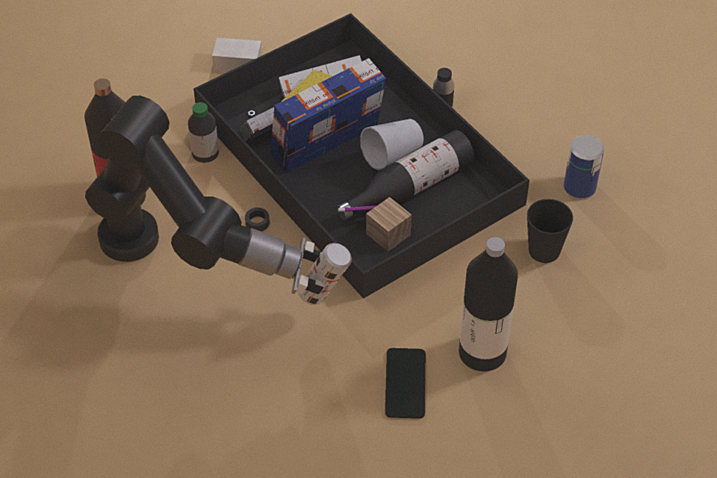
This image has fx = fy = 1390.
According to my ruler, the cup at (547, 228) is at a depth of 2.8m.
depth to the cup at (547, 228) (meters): 2.8
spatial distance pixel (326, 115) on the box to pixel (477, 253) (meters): 0.4
